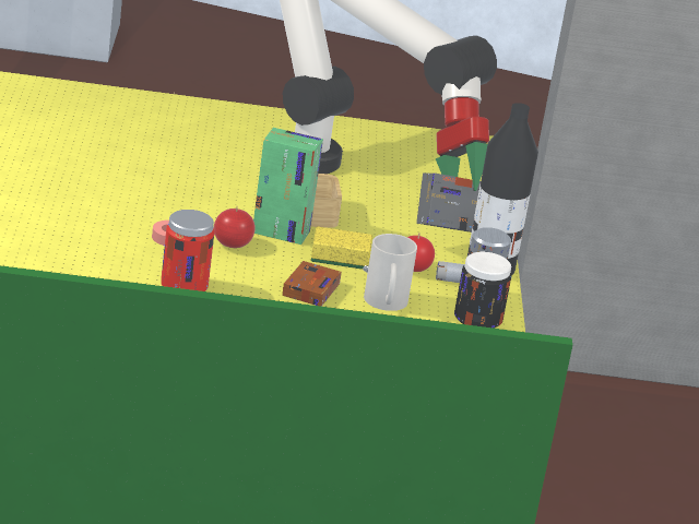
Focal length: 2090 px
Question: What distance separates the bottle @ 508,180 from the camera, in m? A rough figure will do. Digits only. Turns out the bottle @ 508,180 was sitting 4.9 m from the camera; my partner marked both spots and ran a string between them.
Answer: 4.9

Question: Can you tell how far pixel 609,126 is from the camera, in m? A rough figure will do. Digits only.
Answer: 6.5

